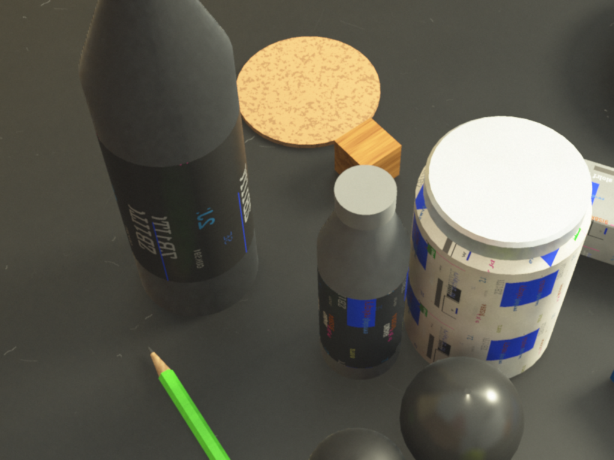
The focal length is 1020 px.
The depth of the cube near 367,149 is 66.4cm.
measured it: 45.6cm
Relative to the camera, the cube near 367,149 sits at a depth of 45.6cm.
